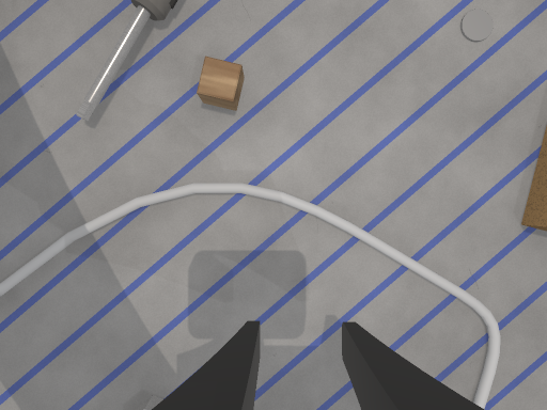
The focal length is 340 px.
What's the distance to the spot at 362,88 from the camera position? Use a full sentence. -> The z-distance from the camera to the spot at 362,88 is 0.202 m.
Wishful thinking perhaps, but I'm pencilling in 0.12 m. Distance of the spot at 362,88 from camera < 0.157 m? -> No
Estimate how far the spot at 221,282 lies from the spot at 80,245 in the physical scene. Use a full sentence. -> Measured in 3D, the distance from the spot at 80,245 to the spot at 221,282 is 0.087 m.
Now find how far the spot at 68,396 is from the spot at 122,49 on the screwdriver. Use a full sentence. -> The Euclidean distance from the spot at 122,49 on the screwdriver to the spot at 68,396 measures 0.205 m.
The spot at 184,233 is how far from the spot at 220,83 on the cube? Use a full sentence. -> In the real scene, the spot at 220,83 on the cube and the spot at 184,233 are separated by 0.088 m, point to point.
